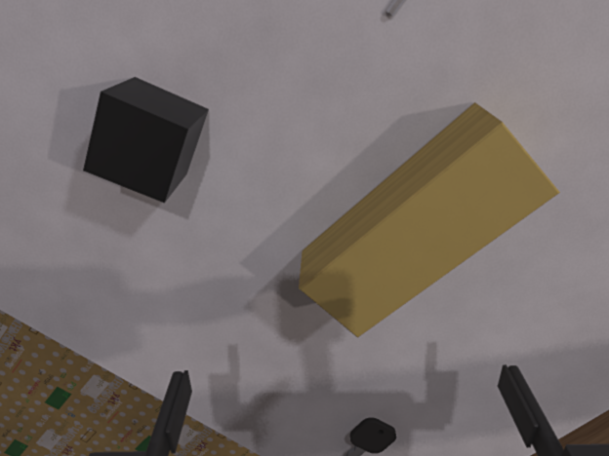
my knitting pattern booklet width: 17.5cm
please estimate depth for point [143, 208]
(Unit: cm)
21.6cm or so.
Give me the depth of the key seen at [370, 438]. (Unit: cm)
Looks like 27.8cm.
